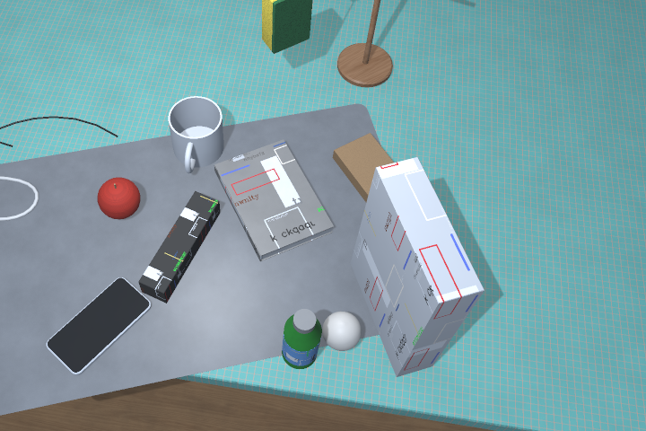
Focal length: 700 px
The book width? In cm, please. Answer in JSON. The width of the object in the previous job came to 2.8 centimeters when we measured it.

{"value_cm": 13}

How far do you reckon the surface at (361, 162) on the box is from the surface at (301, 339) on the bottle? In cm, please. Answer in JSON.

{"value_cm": 36.7}

